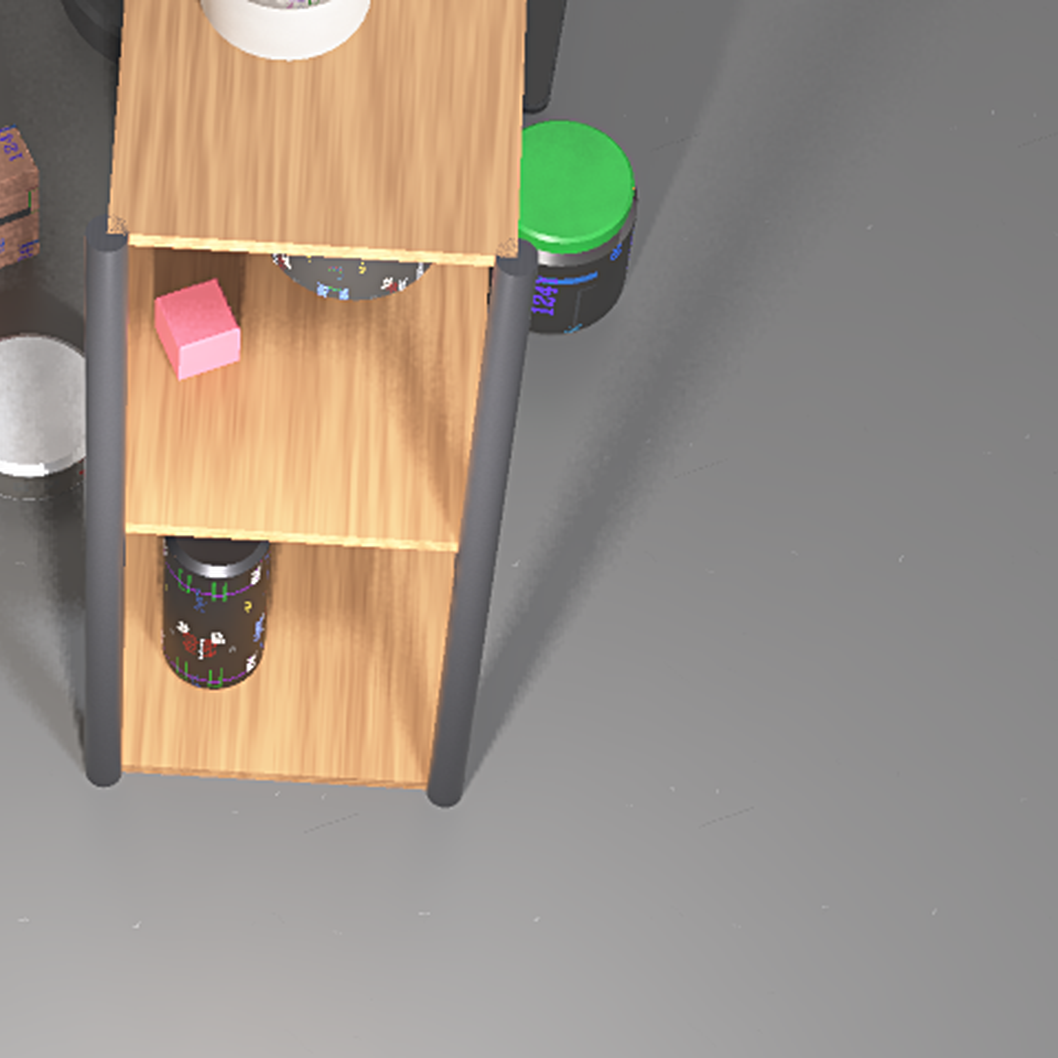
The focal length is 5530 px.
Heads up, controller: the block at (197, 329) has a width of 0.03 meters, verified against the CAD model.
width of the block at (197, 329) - 0.03 meters
